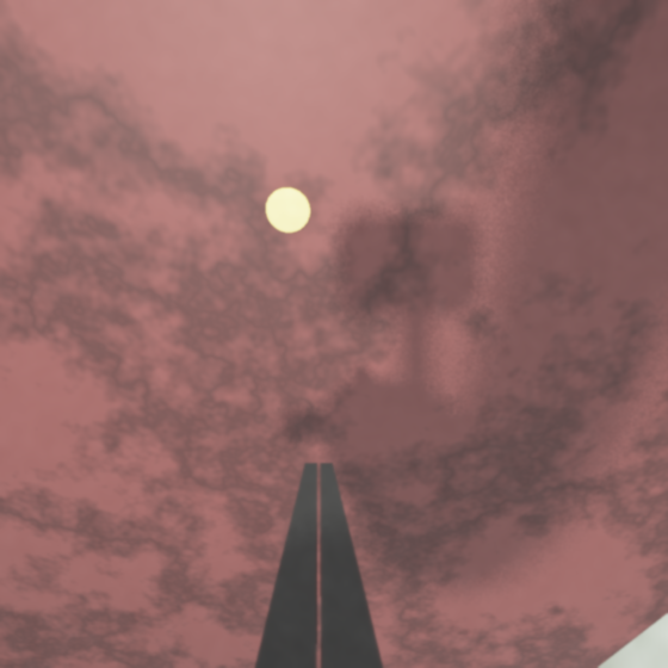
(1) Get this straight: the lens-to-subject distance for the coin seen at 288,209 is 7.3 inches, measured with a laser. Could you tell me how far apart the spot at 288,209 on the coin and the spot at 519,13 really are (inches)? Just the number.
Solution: 4.4
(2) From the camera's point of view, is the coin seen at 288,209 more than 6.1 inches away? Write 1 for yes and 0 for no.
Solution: 1
